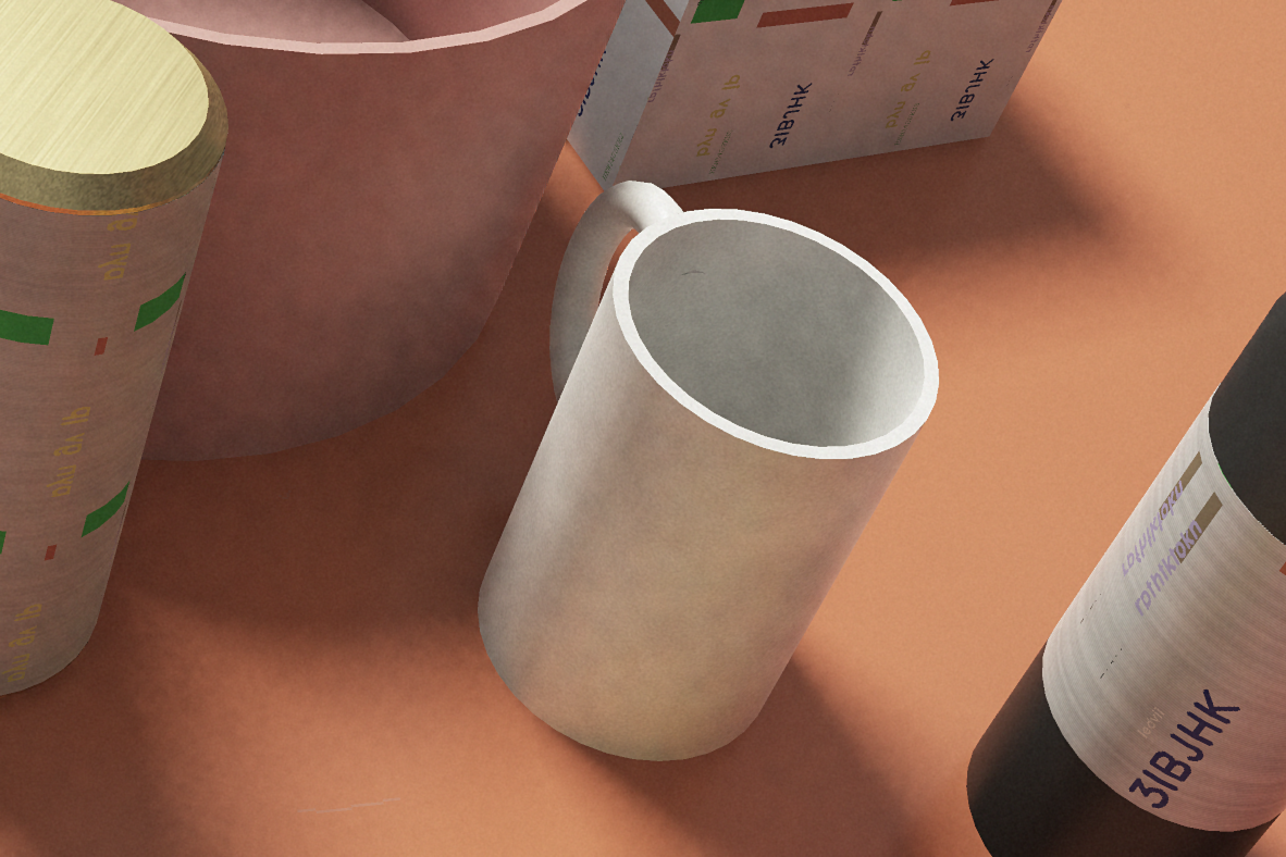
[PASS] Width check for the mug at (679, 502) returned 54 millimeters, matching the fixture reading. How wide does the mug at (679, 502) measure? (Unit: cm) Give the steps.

Actual span ≈ 5.4 cm (your figure)
There's nothing to calculate: the width is 5.4 cm.
